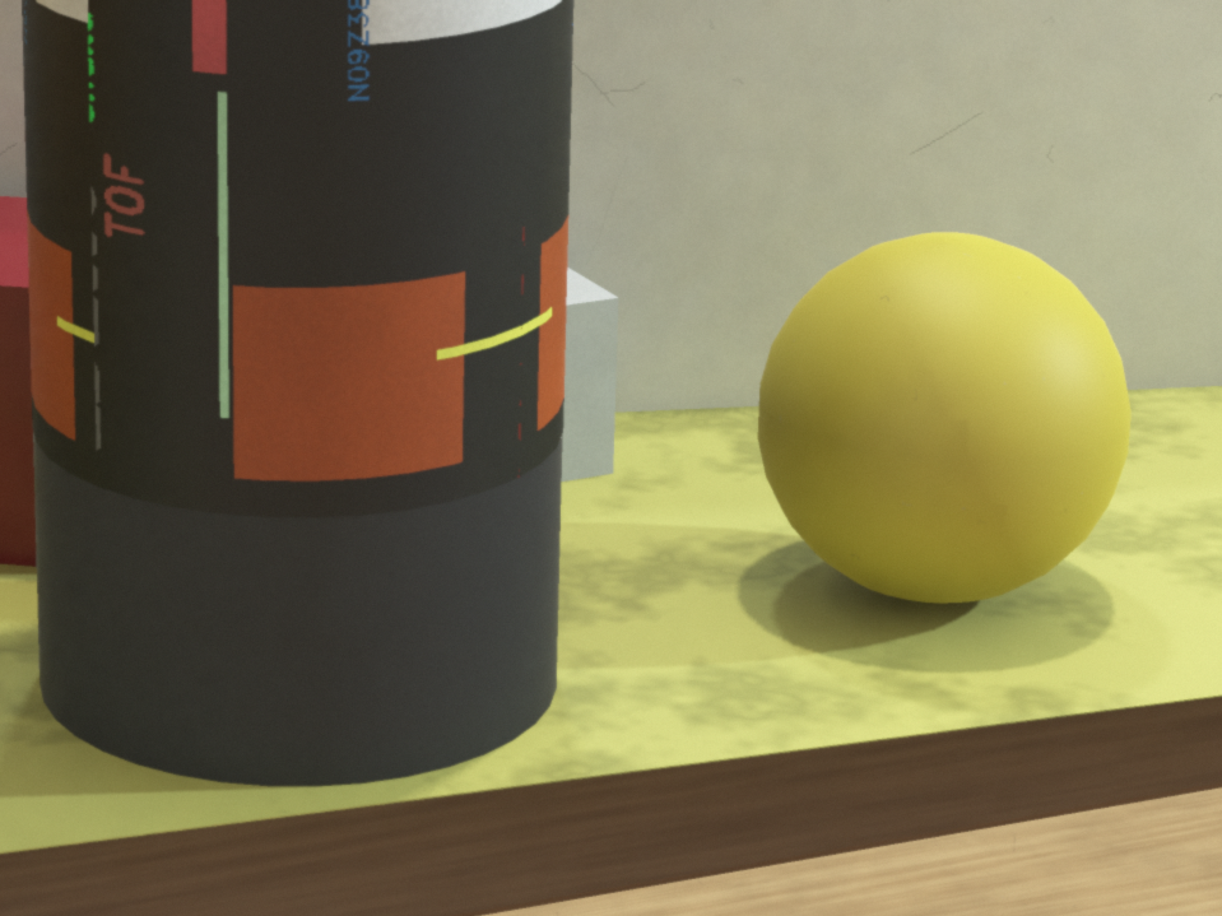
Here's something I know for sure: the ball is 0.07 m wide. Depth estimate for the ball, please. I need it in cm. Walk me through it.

True size = 7.0 cm (your figure)
Edges: (758, 417), (1129, 417)
Size in the image = 1129 - 758 = 371 px
Focal length ~ 3980 px
Depth = focal length * true size / size in the image = 3980 * 7.0 / 371 = 75.1 cm
